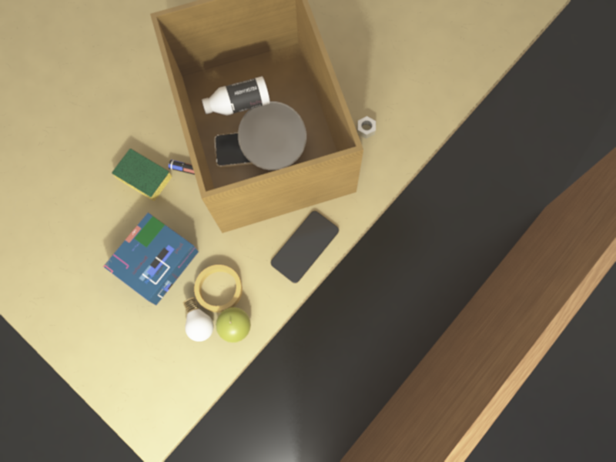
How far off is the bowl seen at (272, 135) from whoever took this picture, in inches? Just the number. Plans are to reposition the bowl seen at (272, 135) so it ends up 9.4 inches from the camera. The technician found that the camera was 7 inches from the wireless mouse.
49.3
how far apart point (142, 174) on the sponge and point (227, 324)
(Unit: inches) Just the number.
15
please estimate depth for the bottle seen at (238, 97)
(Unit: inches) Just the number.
46
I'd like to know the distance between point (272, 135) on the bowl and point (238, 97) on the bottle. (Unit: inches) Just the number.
4.9
